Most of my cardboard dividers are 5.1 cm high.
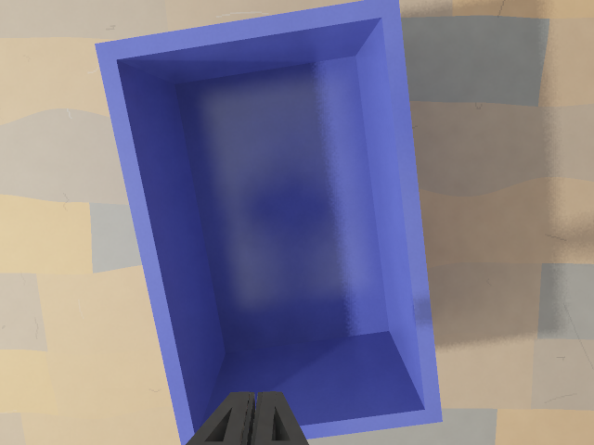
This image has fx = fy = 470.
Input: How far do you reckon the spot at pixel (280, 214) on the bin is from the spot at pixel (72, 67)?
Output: 11 cm.
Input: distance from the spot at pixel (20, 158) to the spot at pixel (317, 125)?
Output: 13.3 cm.
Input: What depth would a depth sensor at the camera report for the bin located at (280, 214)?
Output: 20.9 cm.
